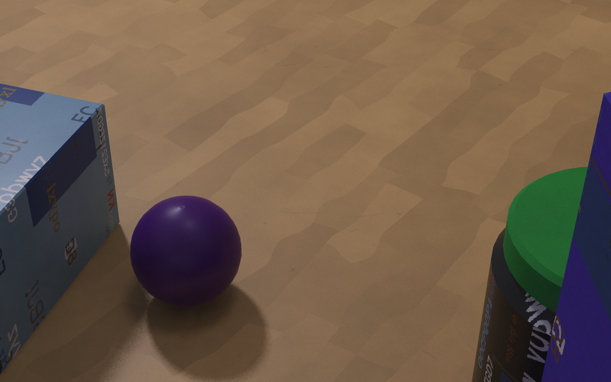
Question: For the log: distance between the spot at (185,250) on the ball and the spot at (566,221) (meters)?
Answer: 0.16 m

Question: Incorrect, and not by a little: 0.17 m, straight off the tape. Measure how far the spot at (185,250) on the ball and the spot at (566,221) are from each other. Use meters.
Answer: 0.17 m

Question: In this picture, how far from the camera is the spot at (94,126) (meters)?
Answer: 0.482 m

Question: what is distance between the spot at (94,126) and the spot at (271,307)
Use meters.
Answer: 0.12 m

